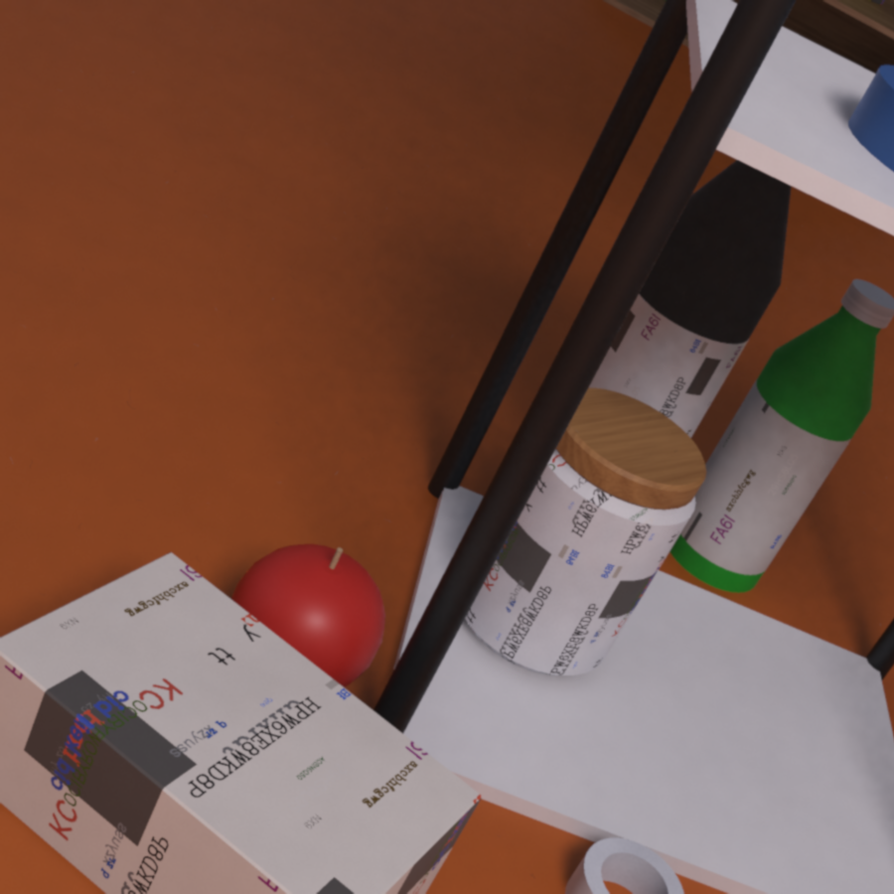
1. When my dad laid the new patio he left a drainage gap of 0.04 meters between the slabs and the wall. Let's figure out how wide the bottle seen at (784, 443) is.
That'd be about 0.064 meters.
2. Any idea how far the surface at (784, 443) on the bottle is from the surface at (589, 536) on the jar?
About 0.2 meters, straight-line.
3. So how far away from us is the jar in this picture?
Maybe 0.664 meters.
